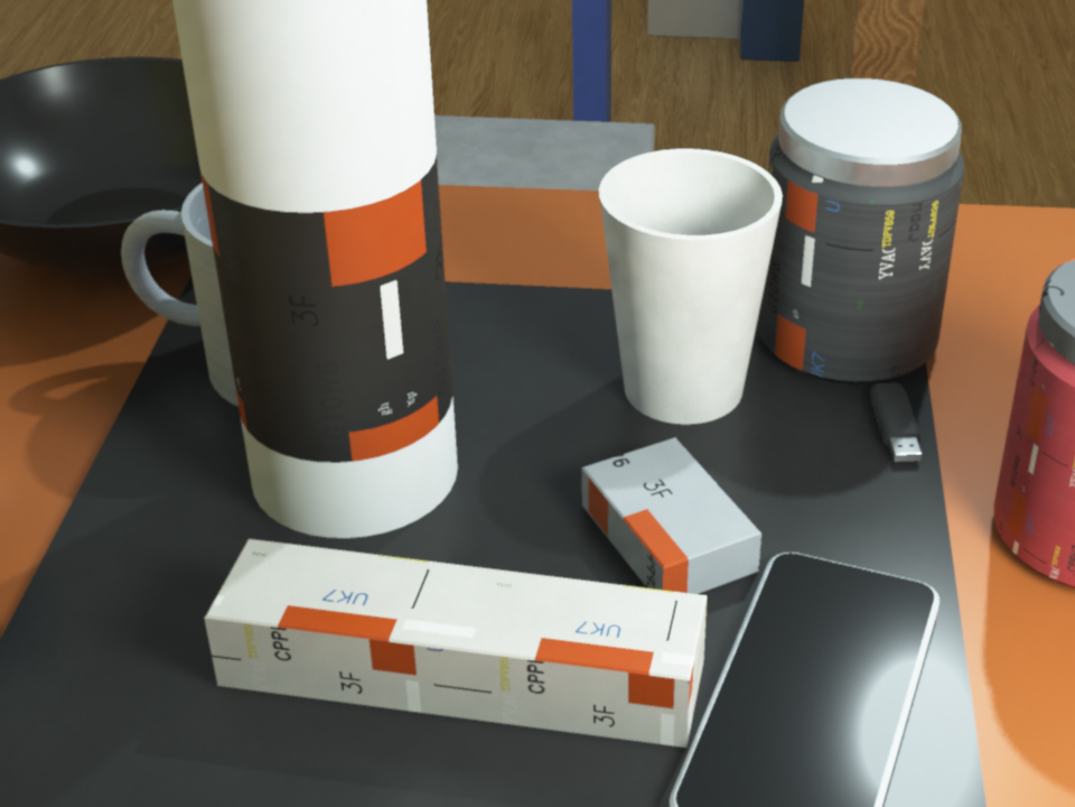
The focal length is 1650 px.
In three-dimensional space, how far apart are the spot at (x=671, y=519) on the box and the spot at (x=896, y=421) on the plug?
approx 0.134m

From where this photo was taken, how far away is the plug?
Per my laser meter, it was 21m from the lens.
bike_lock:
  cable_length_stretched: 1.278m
Roughly 0.75m. The 21m figure must have the wrong number or unit.

